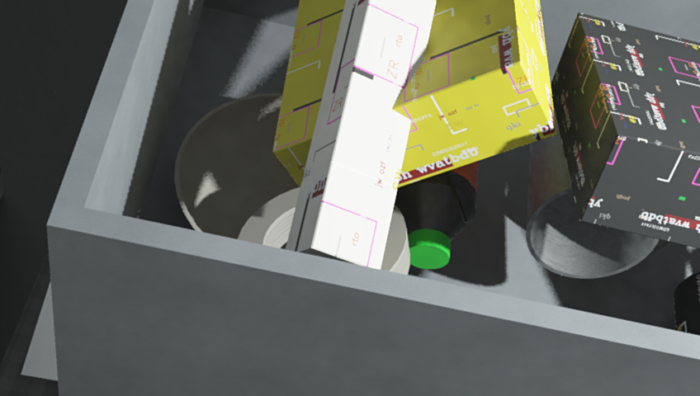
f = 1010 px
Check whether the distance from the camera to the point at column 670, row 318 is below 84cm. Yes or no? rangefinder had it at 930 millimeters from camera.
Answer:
No
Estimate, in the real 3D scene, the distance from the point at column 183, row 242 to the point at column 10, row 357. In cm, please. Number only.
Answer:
29.1
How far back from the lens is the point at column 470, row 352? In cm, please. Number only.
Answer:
62
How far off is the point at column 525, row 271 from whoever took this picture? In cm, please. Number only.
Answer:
92.7
